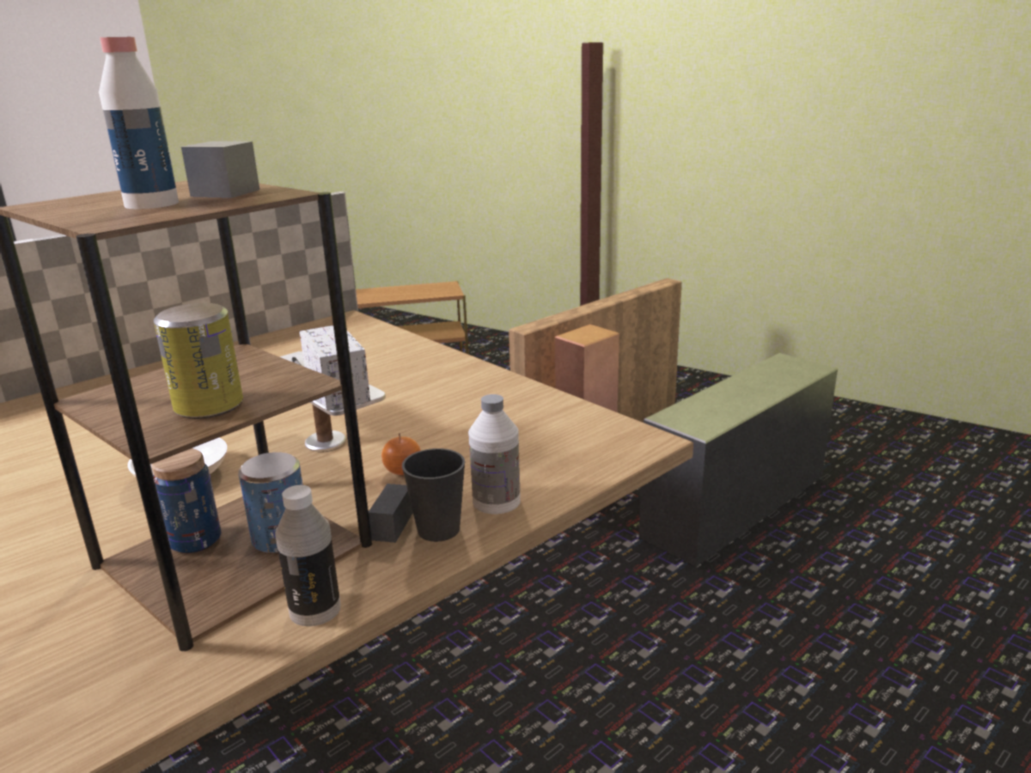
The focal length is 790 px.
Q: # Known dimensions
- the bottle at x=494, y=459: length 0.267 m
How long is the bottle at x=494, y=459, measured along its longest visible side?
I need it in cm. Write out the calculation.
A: Actual span ≈ 26.7 cm, as given
Answer: 26.7 cm
